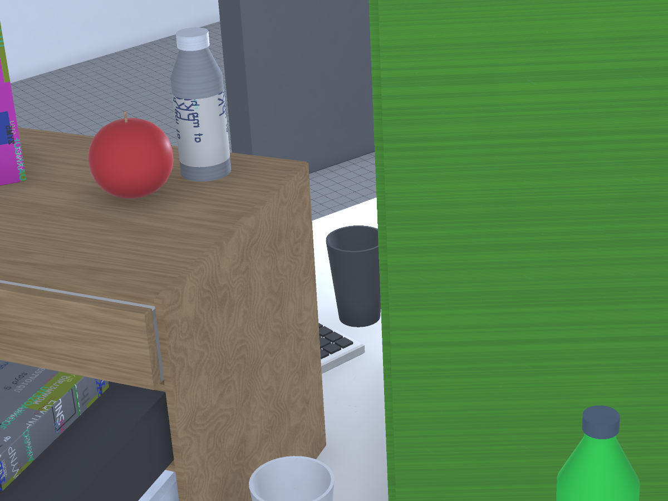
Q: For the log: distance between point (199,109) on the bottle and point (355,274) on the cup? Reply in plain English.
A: Straight-line distance, point (199,109) on the bottle to point (355,274) on the cup: 44.8 cm.
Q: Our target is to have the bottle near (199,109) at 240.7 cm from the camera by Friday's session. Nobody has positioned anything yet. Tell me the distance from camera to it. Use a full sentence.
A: Along the camera's viewing axis, the bottle near (199,109) is 124.7 cm out.
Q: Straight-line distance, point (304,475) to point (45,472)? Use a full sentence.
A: The 3D distance between point (304,475) and point (45,472) comes to 24.4 cm.
